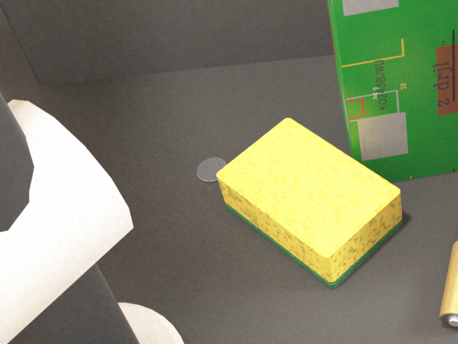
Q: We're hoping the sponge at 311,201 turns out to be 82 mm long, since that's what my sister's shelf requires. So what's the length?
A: 106 mm.
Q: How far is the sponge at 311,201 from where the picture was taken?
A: 529 mm.
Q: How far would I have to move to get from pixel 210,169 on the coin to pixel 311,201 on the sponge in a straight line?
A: 104 mm.
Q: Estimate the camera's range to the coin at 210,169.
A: 604 mm.
